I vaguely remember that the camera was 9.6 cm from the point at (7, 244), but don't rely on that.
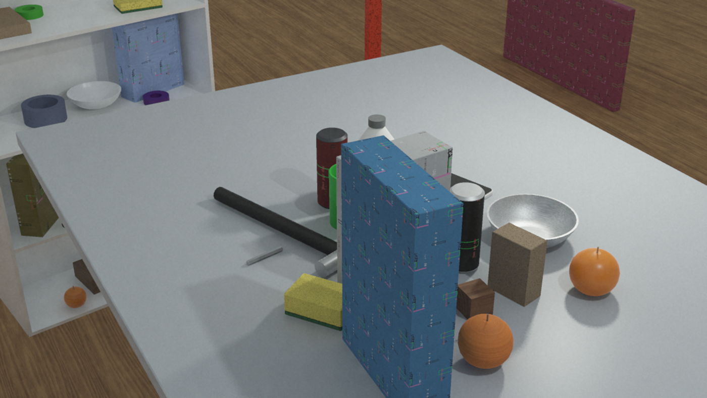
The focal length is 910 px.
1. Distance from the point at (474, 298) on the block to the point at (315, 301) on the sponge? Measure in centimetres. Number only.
22.3
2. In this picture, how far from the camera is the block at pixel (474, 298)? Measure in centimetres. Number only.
128.1
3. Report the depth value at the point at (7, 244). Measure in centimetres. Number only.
232.8
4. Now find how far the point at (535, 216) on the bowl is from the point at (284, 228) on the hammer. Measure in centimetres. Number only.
41.8
